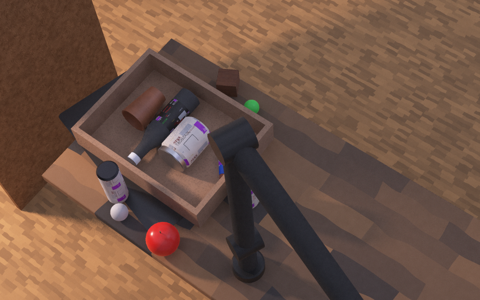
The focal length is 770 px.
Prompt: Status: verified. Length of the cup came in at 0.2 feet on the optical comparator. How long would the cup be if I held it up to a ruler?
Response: 0.2 feet.

